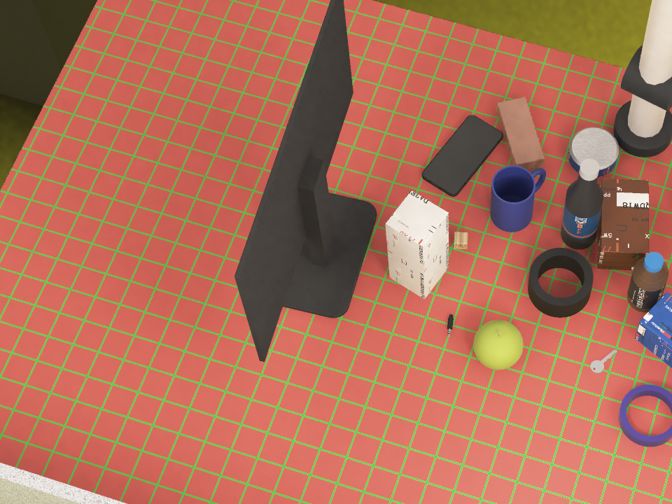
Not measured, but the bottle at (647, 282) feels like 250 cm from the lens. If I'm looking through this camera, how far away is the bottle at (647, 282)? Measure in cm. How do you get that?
True size ~ 5.4 cm
Edges: (631, 277), (665, 286)
Apparent size = sqrt((665 - 631)**2 + (286 - 277)**2) = 35 px
Focal length ~ 1530 px
Distance from the camera = focal length * true size / apparent size = 1530 * 5.4 / 35 = 236.1 cm
